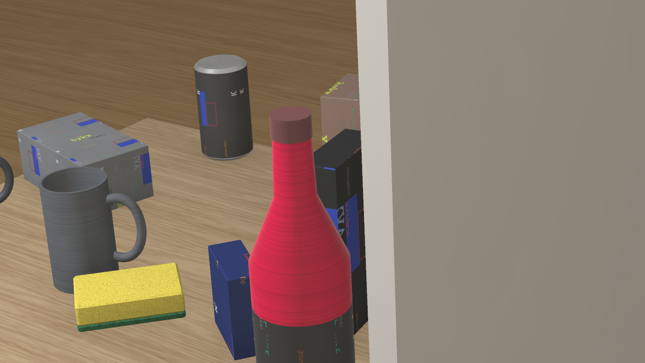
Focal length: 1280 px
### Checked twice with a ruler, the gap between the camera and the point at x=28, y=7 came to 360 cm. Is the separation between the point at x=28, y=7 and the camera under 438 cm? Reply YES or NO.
YES

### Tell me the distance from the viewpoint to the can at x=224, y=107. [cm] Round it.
about 118 cm

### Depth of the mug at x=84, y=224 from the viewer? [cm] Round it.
about 96 cm

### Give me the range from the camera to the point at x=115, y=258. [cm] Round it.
about 99 cm

